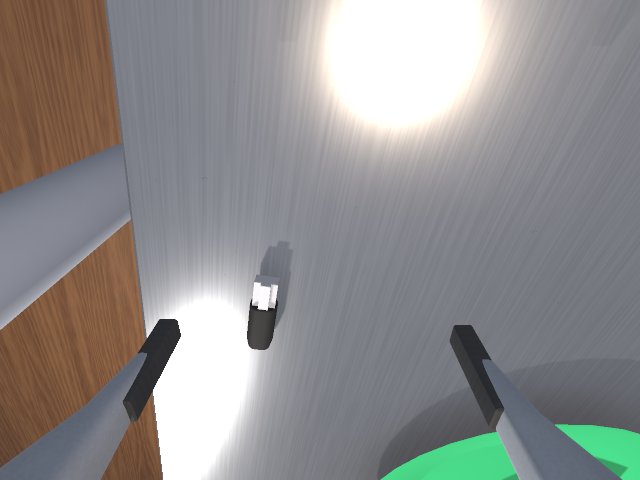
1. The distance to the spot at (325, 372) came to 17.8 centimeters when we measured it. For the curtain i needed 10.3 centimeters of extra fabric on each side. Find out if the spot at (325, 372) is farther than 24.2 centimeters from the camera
No.
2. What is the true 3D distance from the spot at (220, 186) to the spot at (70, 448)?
Around 8.8 centimeters.
